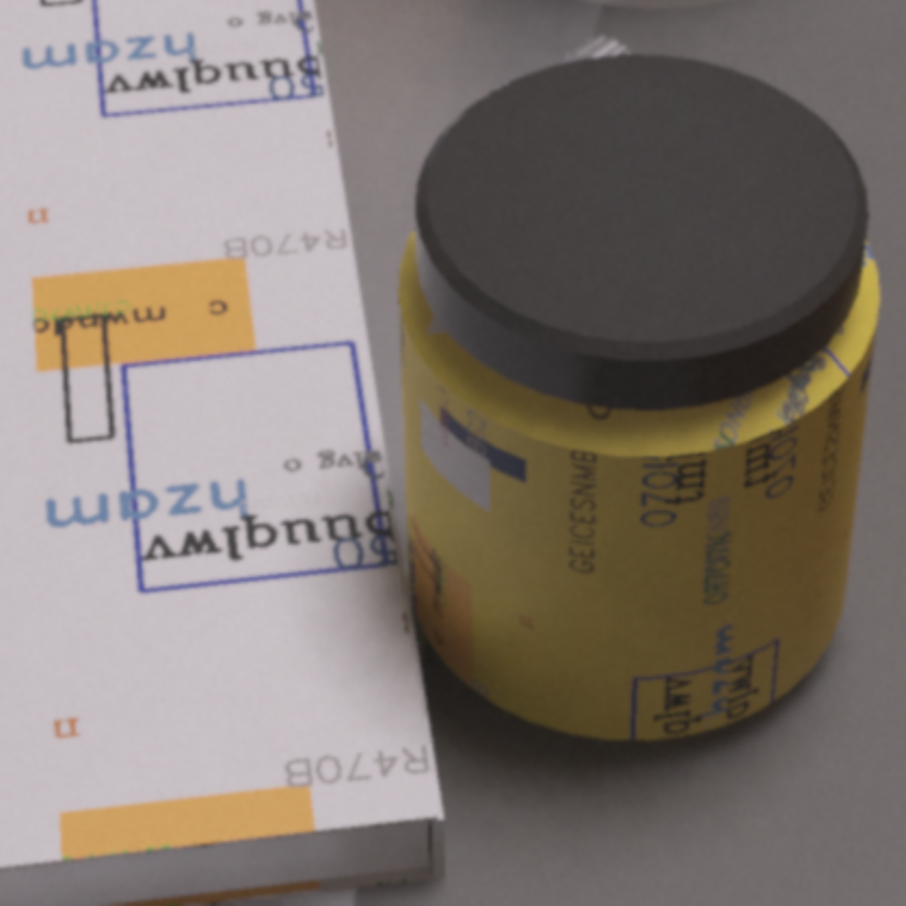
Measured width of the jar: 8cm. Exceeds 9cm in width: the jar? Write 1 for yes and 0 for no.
0
